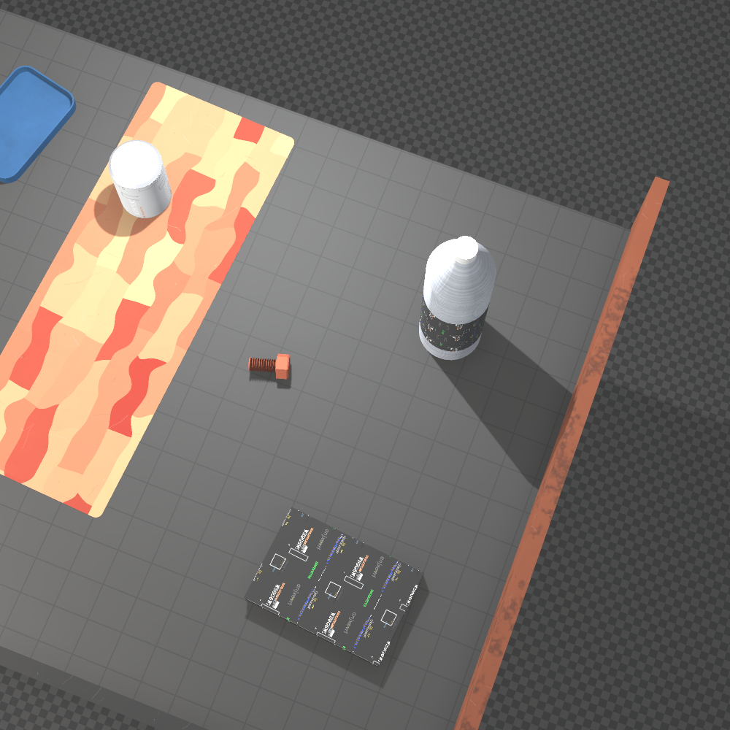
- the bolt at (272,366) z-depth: 1.94 m
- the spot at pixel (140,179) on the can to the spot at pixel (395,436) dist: 0.5 m
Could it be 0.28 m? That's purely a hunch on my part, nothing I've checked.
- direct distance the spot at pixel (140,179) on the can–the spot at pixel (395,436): 0.5 m
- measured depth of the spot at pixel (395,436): 1.94 m
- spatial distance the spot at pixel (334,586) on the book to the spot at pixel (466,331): 0.38 m
